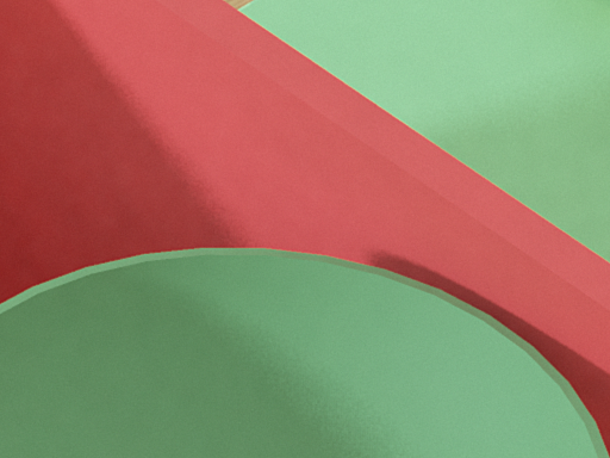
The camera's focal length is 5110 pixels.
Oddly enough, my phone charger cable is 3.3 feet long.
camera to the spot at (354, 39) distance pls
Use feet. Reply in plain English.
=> About 5.5 feet from the camera.
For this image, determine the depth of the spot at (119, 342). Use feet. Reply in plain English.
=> The camera is 4.6 feet from the spot at (119, 342).
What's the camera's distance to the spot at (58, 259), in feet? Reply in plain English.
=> Looks like 5.1 feet.
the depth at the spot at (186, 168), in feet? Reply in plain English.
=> Depth: 4.8 feet.
